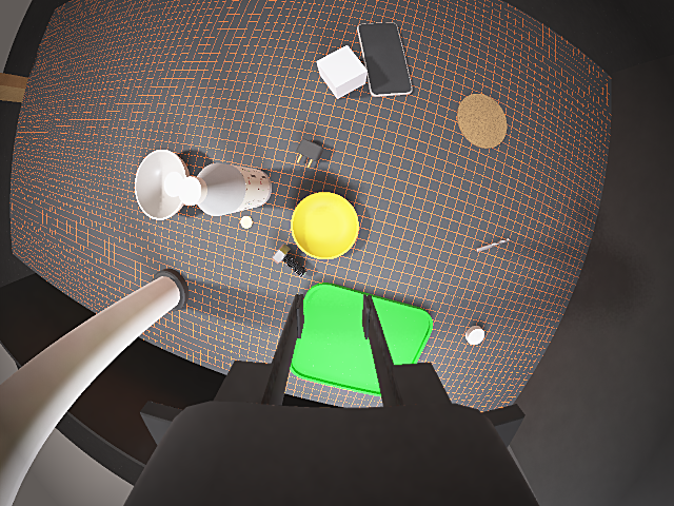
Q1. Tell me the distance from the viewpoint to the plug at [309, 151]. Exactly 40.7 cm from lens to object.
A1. 40.7 cm

